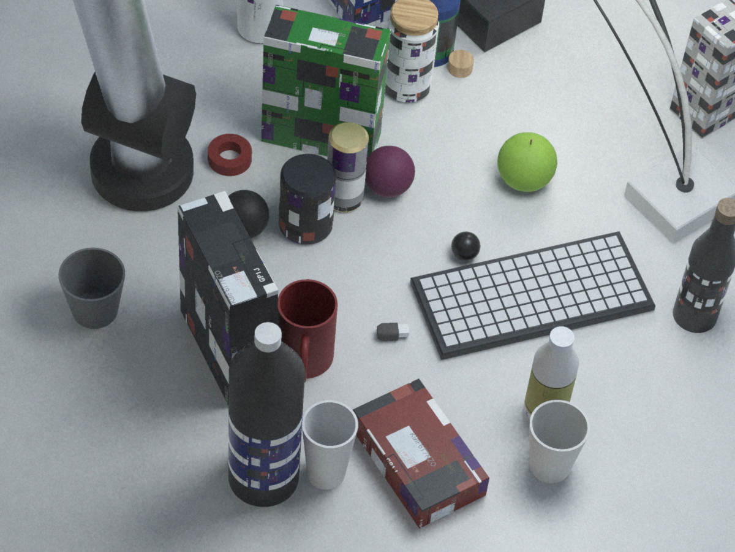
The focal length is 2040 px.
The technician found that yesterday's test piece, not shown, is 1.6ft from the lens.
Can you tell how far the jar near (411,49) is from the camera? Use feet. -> About 9.3ft.
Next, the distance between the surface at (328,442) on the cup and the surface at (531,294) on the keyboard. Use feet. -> About 1.2ft.
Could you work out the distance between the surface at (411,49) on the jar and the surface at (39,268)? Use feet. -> About 1.9ft.
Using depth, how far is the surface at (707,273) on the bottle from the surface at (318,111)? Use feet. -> About 1.9ft.
